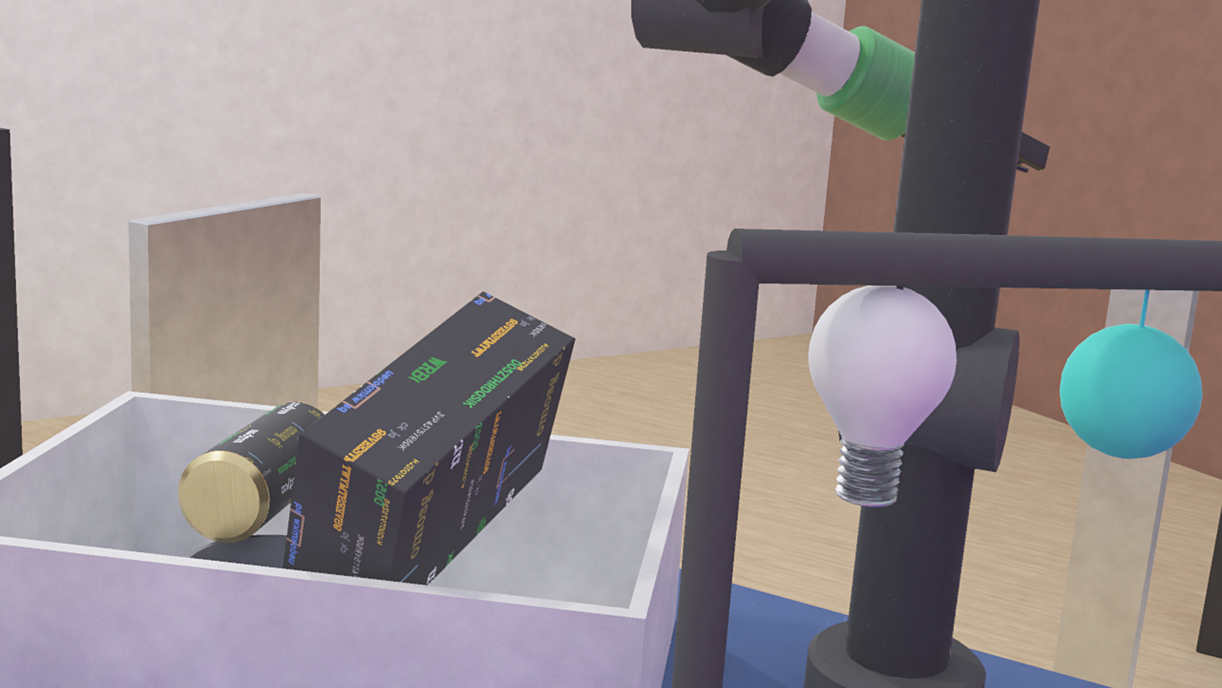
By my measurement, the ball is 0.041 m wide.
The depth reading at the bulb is 0.419 m.
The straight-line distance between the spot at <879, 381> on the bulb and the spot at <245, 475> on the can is 0.294 m.
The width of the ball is 0.041 m.
